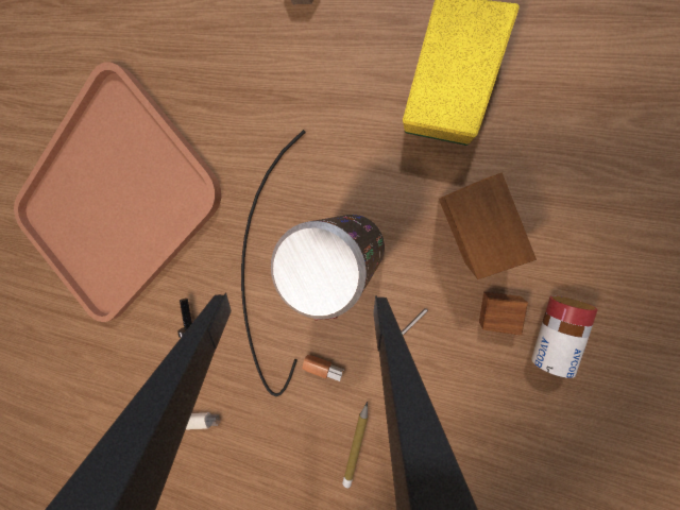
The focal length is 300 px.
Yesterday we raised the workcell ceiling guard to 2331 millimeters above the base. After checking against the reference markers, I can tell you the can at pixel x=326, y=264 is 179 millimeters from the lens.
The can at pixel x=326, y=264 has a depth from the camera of 179 millimeters.
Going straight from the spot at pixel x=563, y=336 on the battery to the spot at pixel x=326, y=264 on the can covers 199 millimeters.
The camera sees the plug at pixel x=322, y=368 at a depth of 309 millimeters.
